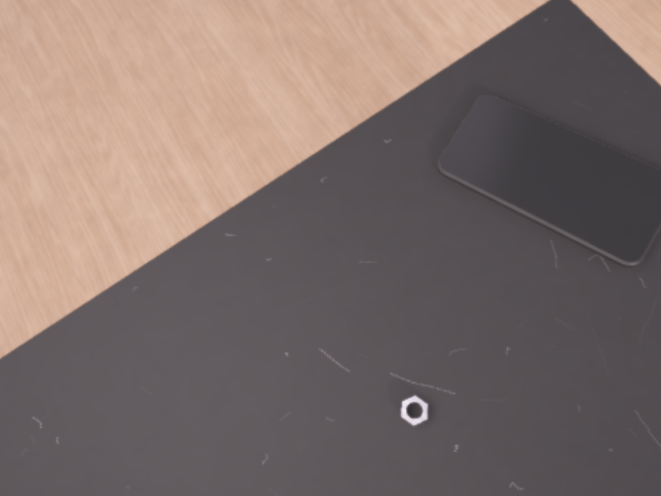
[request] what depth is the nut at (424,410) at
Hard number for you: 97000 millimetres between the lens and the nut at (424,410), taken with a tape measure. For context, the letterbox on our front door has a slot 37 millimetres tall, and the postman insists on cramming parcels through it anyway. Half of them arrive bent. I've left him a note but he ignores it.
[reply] Roughly 388 millimetres. The 97000 millimetres figure must have the wrong number or unit.
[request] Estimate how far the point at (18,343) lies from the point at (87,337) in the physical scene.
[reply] Close to 1215 millimetres.
